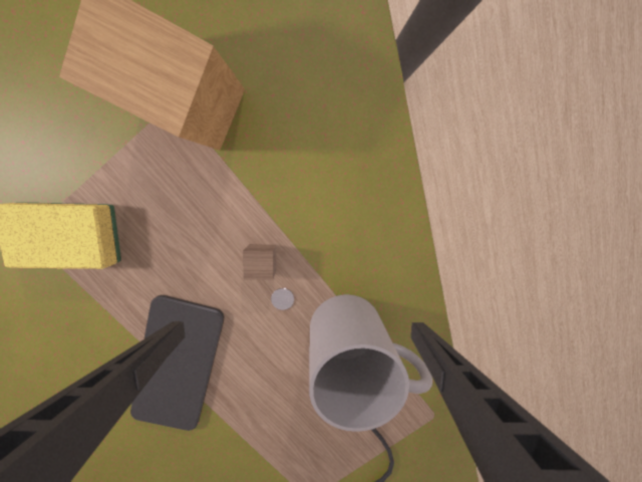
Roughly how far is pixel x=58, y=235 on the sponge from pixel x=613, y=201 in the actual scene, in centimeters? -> 145.1 centimeters
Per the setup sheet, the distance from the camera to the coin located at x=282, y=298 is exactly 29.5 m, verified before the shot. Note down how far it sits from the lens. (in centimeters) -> That 29.5 m doesn't fit this picture. I'd estimate 29.5 centimeters.
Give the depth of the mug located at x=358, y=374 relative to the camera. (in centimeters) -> Approximately 28.5 centimeters.
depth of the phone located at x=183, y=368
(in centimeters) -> The camera is 30.2 centimeters from the phone located at x=183, y=368.
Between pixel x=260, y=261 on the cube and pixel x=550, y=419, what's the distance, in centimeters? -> Approximately 153.4 centimeters.
